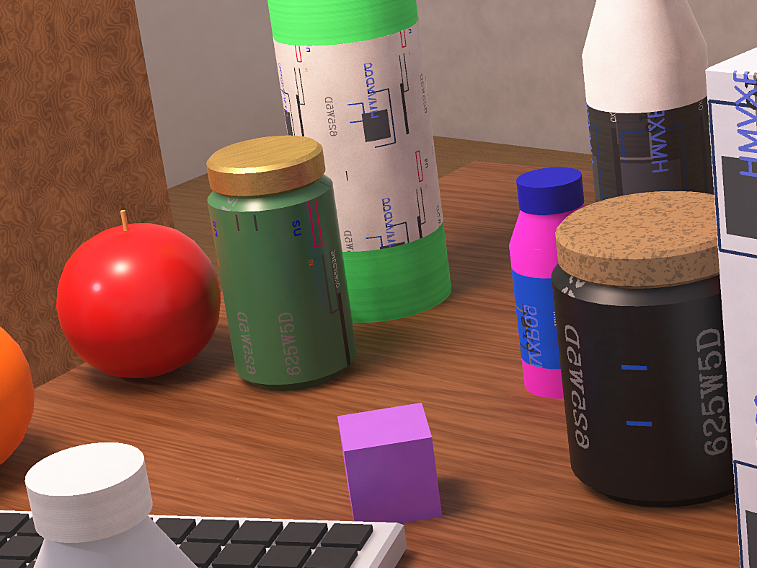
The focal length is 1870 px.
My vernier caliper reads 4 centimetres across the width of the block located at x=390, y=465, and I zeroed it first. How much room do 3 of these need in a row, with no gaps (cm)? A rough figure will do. 12 centimetres.
